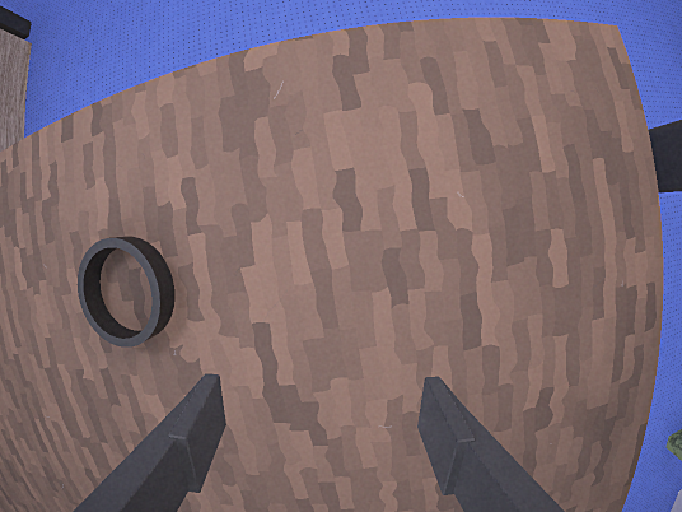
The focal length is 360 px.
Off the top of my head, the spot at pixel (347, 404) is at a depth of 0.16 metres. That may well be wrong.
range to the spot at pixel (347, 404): 0.275 metres
